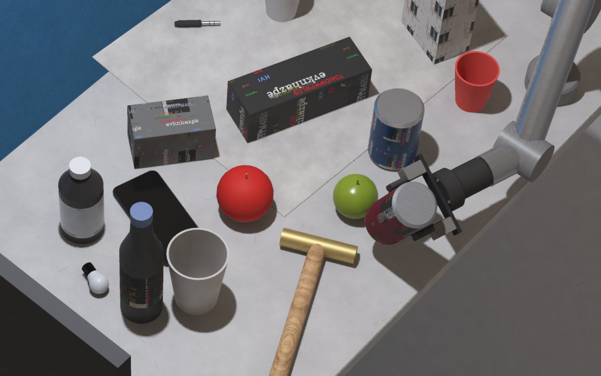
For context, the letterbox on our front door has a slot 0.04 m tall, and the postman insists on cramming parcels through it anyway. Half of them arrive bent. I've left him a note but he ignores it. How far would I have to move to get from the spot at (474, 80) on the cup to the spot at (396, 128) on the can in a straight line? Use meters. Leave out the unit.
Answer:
0.23
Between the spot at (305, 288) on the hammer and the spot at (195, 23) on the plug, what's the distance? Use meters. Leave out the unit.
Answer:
0.52
